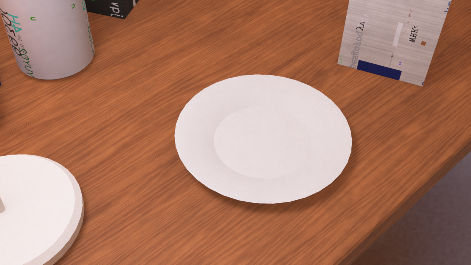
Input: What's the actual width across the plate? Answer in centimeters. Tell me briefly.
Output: For the plate, the width is 15.4 centimeters.
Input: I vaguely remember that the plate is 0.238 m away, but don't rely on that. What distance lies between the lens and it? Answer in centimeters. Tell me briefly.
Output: The z-distance from the camera to the plate is 51.6 centimeters.
